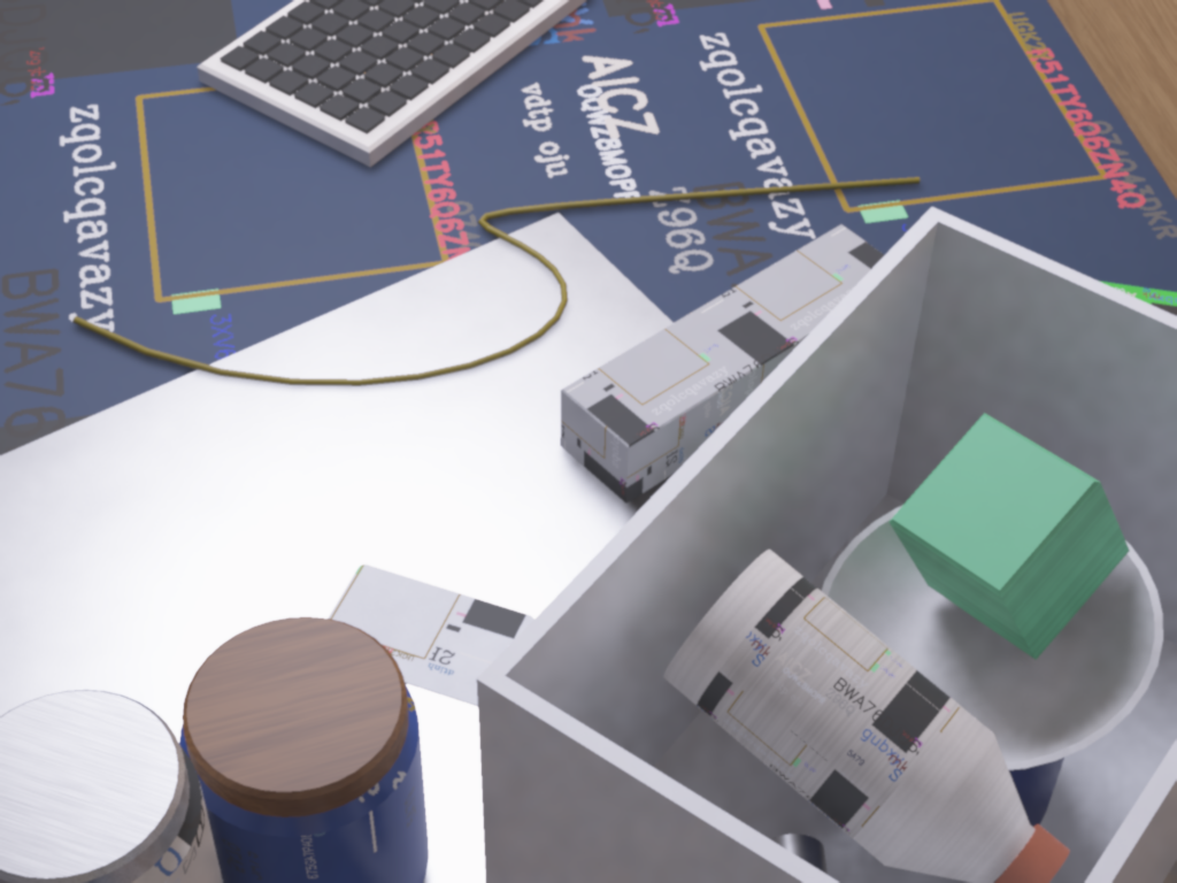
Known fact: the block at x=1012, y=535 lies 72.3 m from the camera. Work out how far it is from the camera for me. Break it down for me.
72.3 m can't be right, so I'll go by the picture.
Real span ≈ 7.4 cm
Edges: (936, 467), (1088, 598)
Apparent span = √((1088 − 936)² + (598 − 467)²) = 201 px
Focal length ≈ 1970 px
Distance = focal length × real span ÷ apparent span = 1970 × 7.4 ÷ 201 = 72.5 cm
